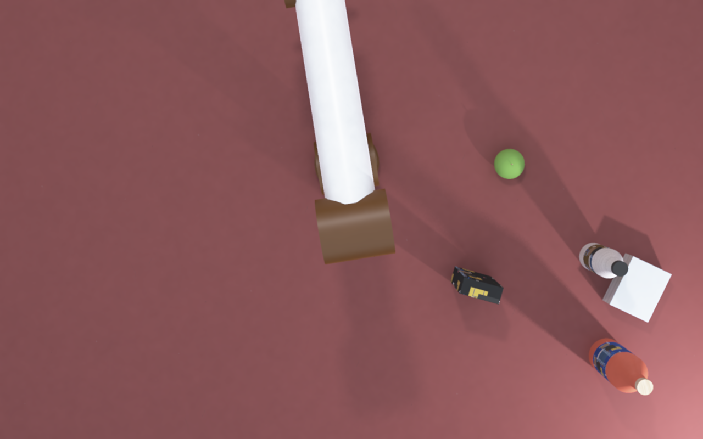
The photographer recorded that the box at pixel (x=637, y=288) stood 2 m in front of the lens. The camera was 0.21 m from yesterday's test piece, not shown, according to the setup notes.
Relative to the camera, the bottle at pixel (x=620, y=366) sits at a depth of 1.88 m.
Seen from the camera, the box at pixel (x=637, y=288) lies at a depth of 2 m.
